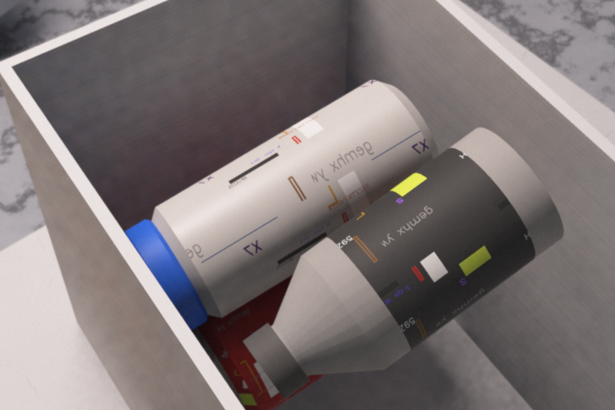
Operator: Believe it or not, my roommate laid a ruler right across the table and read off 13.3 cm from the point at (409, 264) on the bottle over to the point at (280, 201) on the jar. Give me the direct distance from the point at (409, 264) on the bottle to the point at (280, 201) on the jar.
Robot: 13.3 cm
